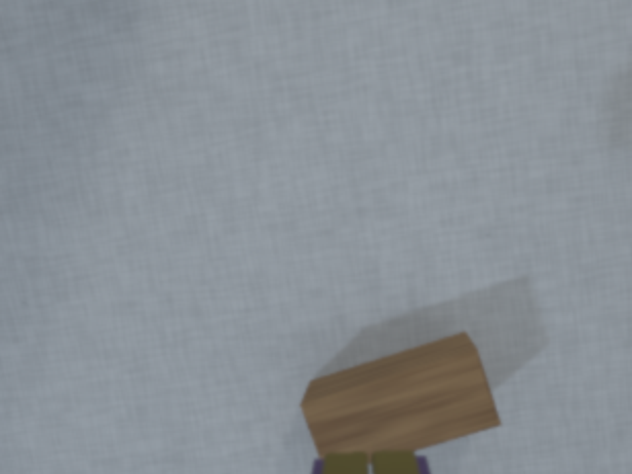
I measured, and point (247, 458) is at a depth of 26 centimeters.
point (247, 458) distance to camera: 26 centimeters
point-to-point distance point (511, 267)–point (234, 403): 15 centimeters
